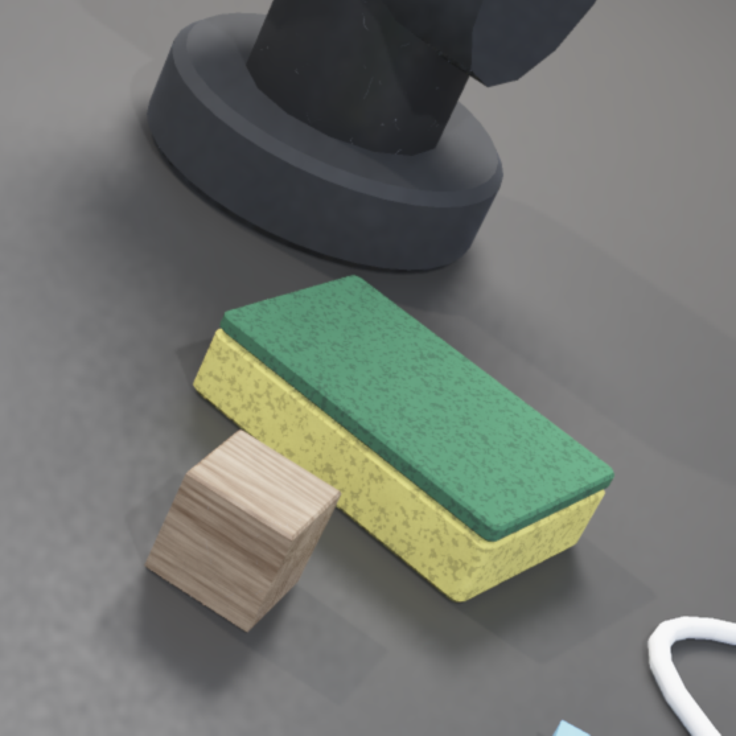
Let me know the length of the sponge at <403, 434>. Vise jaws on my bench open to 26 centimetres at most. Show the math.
Distance ≈ 69.2 cm
Edge pixels: (234, 309), (556, 553)
Span in the image = √((556 - 234)² + (553 - 309)²) = 404 px
Focal length ≈ 2290 px
Physical span = distance · span in the image / focal length = 69.2 · 404 / 2290 = 12.2 cm
